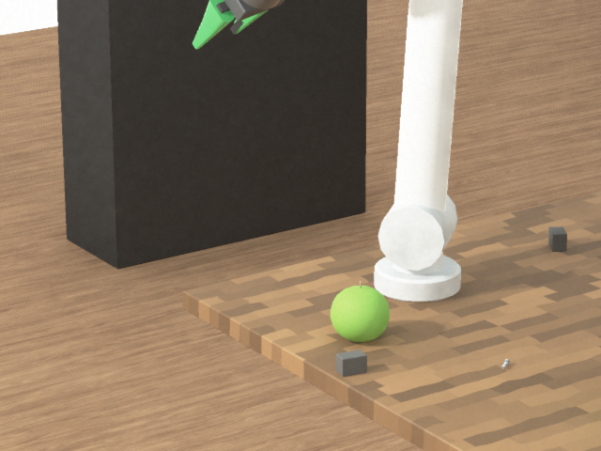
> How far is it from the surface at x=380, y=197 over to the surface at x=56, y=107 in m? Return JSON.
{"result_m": 1.34}
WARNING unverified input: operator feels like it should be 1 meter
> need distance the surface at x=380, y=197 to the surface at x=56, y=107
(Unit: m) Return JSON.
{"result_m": 1.34}
